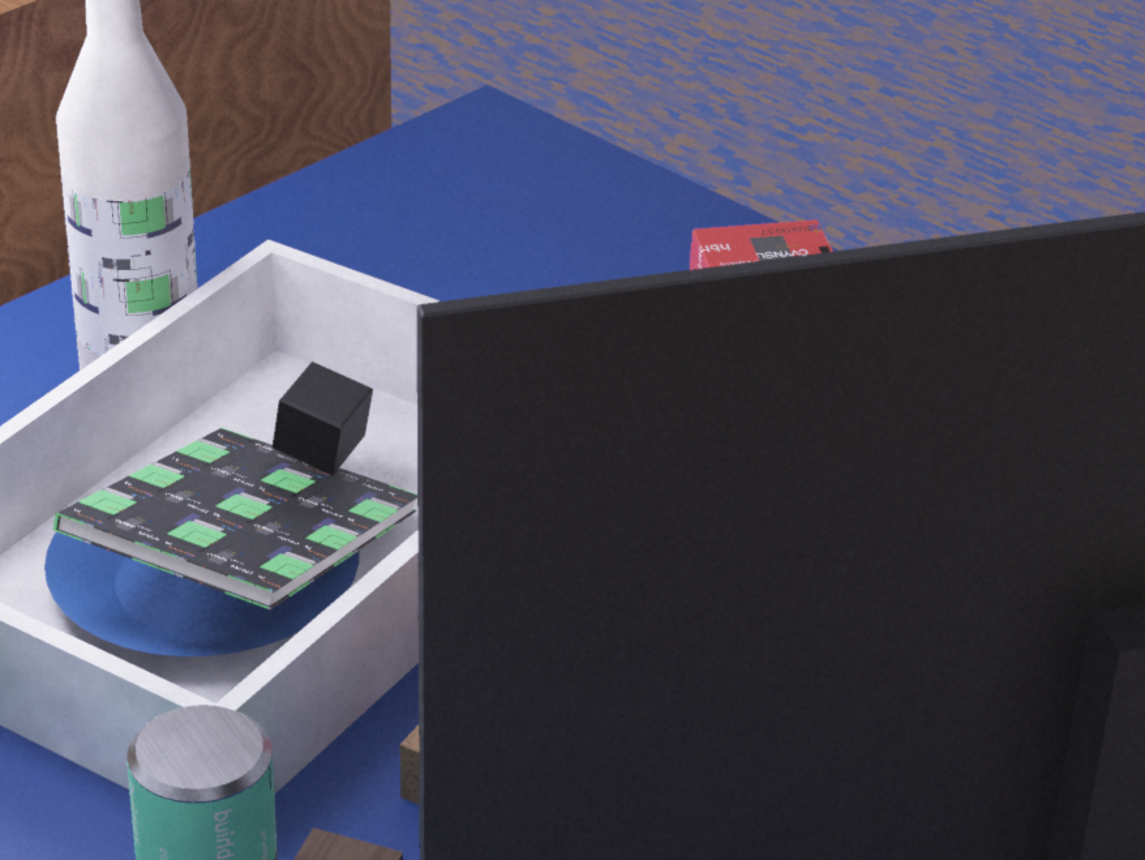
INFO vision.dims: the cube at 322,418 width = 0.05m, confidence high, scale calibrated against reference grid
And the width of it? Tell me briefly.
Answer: The cube at 322,418 has a width of 0.05m.
